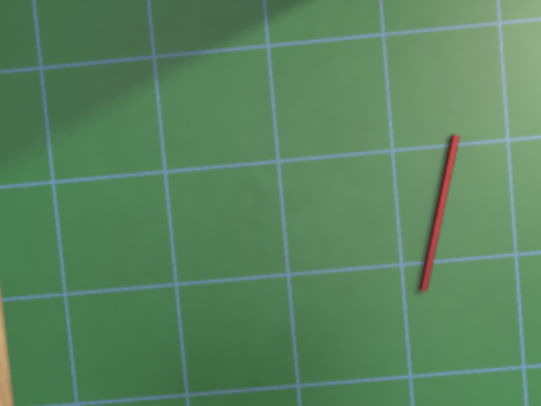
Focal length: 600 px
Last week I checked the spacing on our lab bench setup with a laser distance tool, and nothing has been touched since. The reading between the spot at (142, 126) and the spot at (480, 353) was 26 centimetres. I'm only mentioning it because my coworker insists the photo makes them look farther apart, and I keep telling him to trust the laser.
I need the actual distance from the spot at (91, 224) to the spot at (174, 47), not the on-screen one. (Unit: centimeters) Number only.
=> 12.3
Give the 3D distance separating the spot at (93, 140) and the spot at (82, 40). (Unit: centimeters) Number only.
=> 6.3
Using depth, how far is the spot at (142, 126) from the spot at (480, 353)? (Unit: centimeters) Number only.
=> 26
